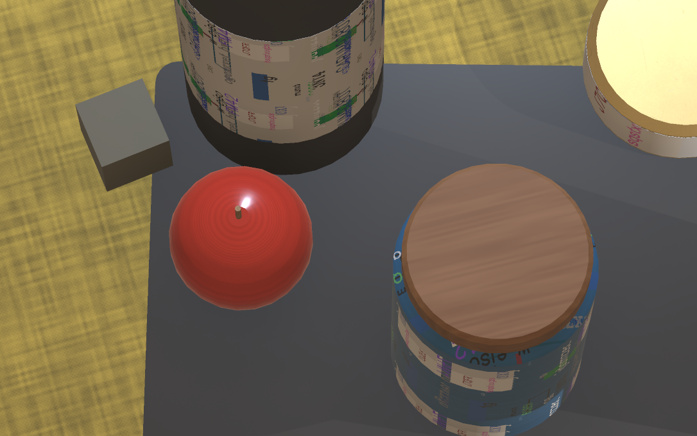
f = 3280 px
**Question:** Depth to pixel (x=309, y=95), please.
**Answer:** 1.37 meters.

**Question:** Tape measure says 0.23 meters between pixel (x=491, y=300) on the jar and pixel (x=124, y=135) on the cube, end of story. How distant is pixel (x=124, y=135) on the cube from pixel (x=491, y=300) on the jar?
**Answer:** 0.23 meters.

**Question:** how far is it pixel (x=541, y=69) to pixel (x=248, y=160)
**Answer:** 0.15 meters.

